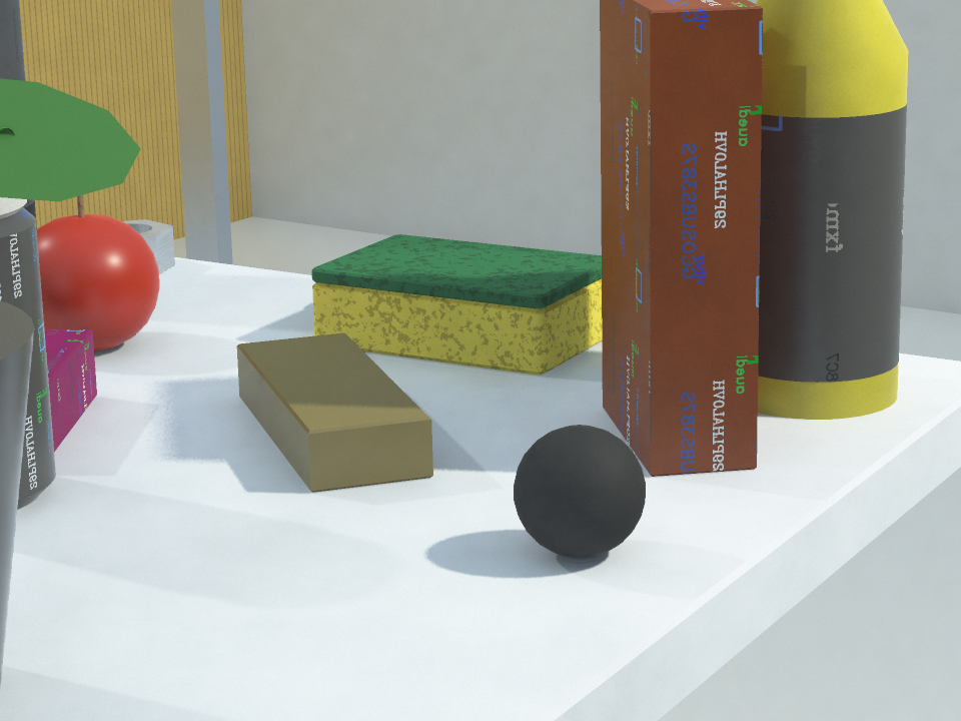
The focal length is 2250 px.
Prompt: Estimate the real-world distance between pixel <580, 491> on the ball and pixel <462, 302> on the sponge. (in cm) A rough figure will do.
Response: 24 cm

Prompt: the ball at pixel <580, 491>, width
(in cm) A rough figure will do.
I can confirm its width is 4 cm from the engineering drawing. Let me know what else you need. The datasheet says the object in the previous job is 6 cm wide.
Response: 4 cm

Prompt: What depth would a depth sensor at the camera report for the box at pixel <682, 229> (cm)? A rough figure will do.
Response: 75 cm

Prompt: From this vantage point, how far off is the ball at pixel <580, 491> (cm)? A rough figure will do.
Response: 68 cm

